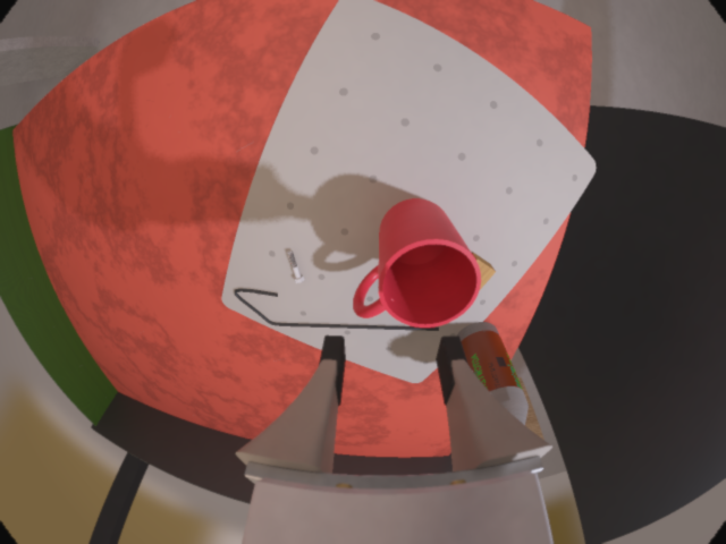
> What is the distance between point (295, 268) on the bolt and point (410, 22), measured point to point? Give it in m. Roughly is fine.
0.25 m.
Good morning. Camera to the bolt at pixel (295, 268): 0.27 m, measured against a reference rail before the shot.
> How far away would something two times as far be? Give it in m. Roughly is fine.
0.54 m.
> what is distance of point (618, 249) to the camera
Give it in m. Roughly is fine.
0.41 m.
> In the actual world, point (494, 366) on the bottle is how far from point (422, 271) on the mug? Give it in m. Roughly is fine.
0.12 m.
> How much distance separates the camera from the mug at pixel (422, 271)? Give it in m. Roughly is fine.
0.25 m.
